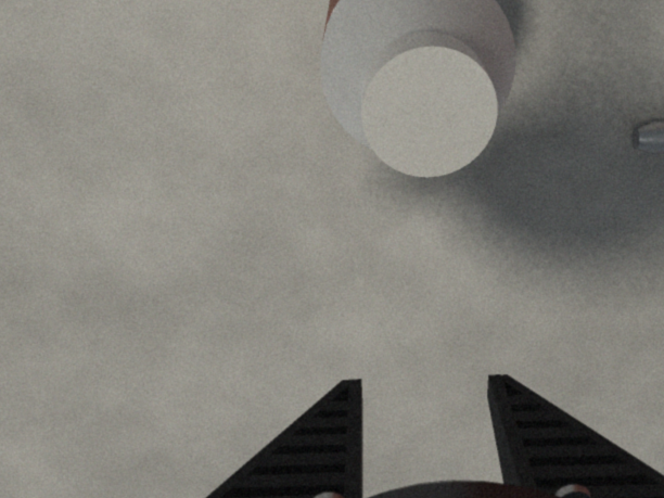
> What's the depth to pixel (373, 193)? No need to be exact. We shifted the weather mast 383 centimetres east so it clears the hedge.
30 centimetres
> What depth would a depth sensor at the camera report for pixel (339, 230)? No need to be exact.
30 centimetres
